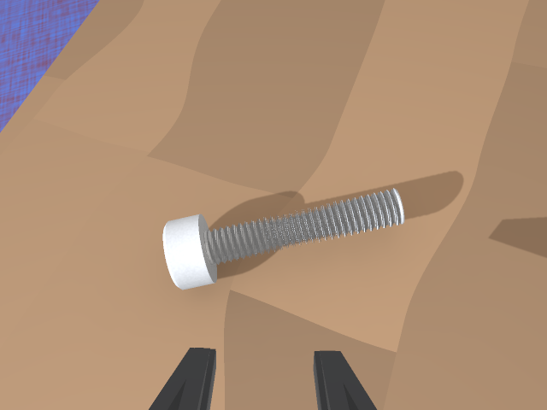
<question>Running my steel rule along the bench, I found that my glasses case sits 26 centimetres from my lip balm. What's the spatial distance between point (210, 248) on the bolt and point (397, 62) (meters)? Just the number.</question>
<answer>0.113</answer>
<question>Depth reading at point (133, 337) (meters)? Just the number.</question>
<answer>0.176</answer>
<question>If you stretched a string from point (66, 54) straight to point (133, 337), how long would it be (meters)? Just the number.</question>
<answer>0.155</answer>
